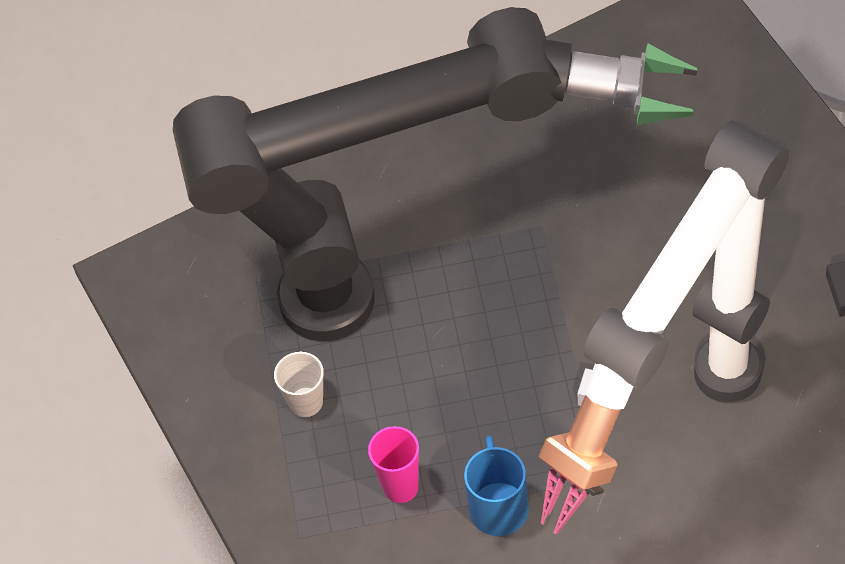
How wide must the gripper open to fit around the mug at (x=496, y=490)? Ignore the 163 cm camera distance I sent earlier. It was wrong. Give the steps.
Depth ≈ 312.3 cm
Edge pixels: (466, 489), (526, 482)
Size in the image = √((526 - 466)² + (489 - 482)²) = 60 px
Focal length ≈ 2410 px
Physical size = depth · size in the image / focal length = 312.3 · 60 / 2410 = 7.8 cm
